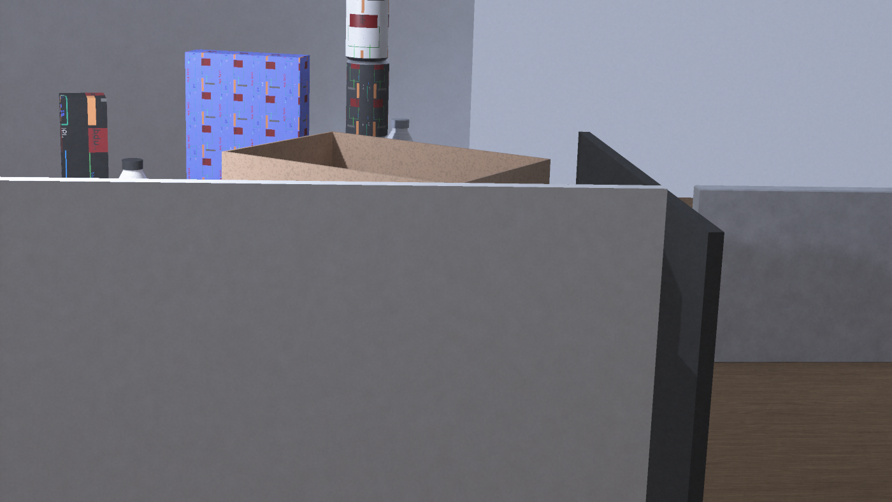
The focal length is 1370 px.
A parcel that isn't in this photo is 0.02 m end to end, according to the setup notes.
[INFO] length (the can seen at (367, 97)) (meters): 0.11
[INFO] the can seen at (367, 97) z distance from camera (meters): 2.12
